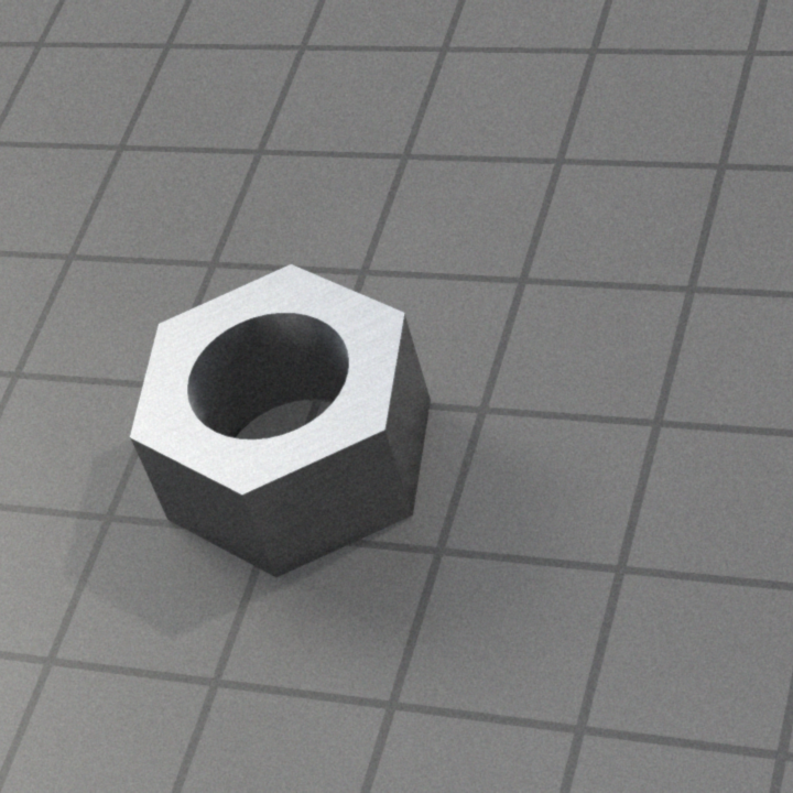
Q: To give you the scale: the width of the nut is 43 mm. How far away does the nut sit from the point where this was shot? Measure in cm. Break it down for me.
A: Physical size ≈ 4.3 cm (your figure)
Edge pixels: (151, 480), (418, 360)
Size in the image = sqrt((418 - 151)^2 + (480 - 360)^2) = 293 px
Focal length ≈ 2340 px
Distance from the camera = focal length * physical size / size in the image = 2340 * 4.3 / 293 = 34.3 cm
